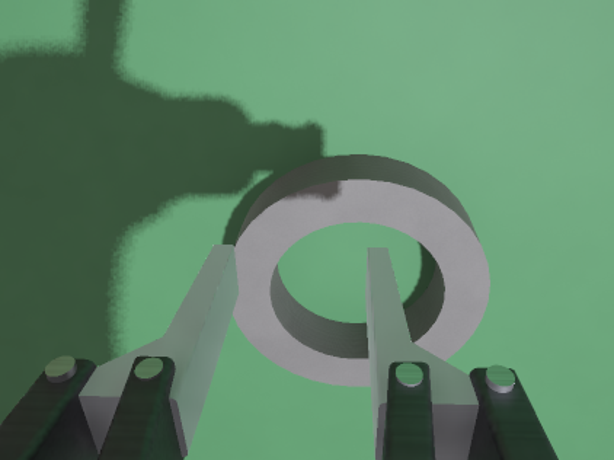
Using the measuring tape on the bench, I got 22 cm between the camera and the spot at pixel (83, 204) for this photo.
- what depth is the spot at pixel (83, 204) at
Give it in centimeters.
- 22 cm
